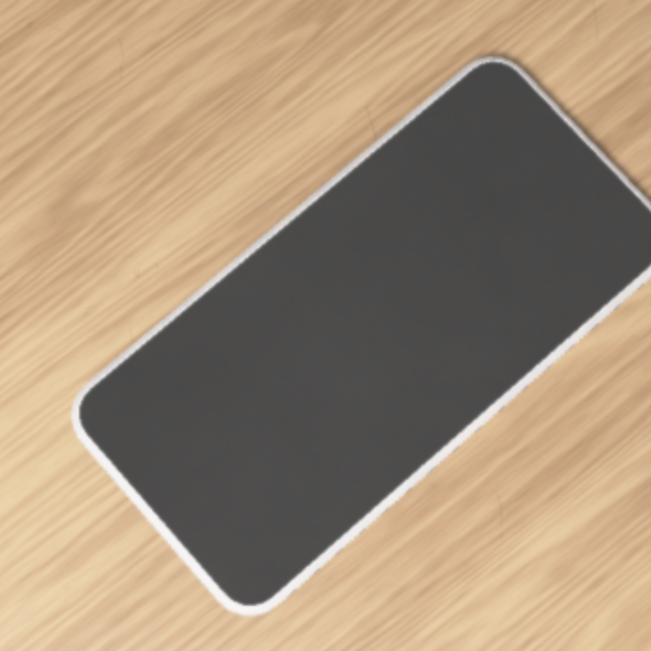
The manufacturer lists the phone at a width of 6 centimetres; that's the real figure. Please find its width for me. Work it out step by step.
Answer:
Real span = 6.0 cm (given)
Answer: 6.0 cm
